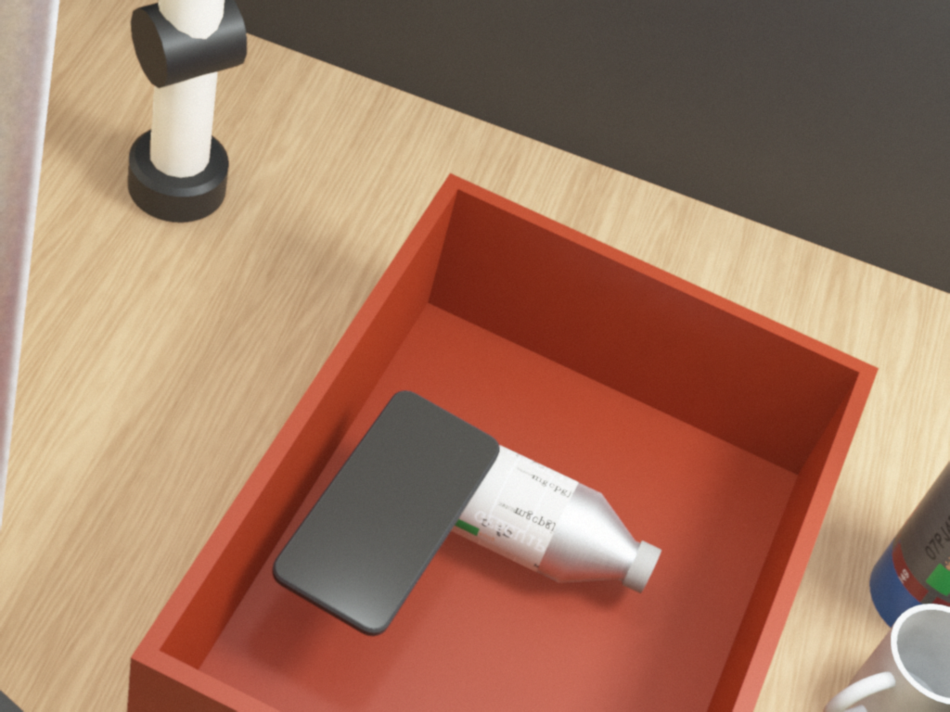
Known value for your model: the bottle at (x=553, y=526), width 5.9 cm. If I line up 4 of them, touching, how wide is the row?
23.6 cm
